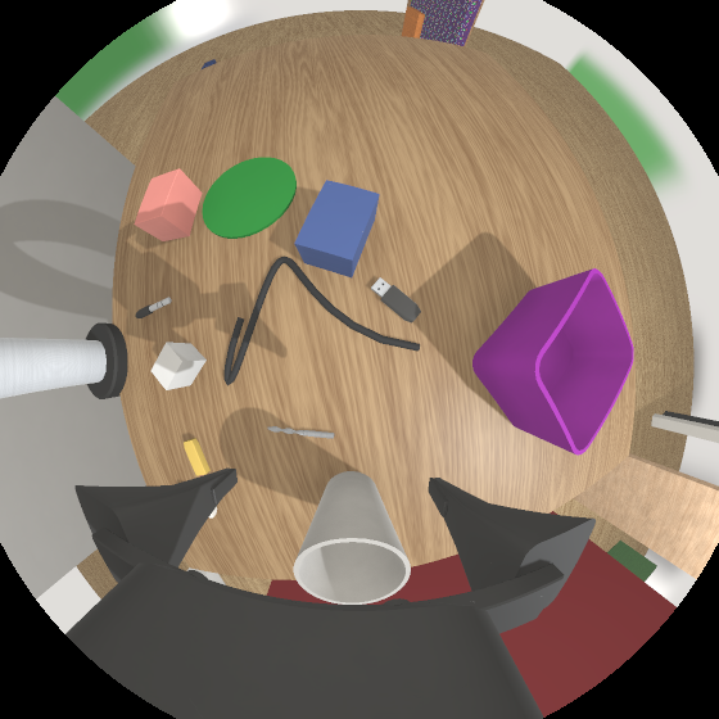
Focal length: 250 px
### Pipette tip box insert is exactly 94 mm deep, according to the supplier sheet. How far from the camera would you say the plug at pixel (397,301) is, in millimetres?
197 mm

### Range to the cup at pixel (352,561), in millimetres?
145 mm

